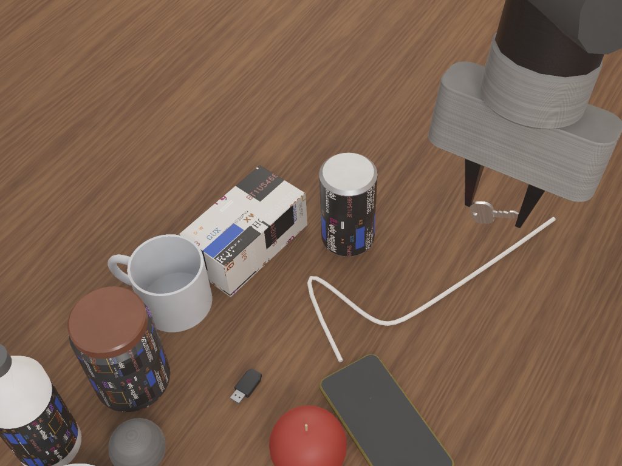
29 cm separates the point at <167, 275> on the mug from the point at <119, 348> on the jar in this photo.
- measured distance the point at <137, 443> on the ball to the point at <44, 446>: 12.4 cm
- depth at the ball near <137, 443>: 107.2 cm
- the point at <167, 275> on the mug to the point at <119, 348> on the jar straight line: 29 cm
